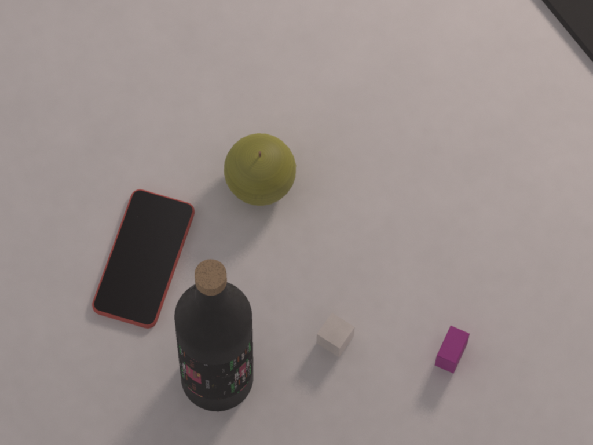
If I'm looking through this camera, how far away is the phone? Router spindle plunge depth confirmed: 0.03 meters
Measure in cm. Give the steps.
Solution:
Real size ≈ 7.2 cm
Opposite edges: (112, 247), (174, 269)
Size in the image = √((174 − 112)² + (269 − 247)²) = 66 px
Focal length ≈ 2430 px
Distance from the camera = focal length × real size ÷ size in the image = 2430 × 7.2 ÷ 66 = 265.1 cm
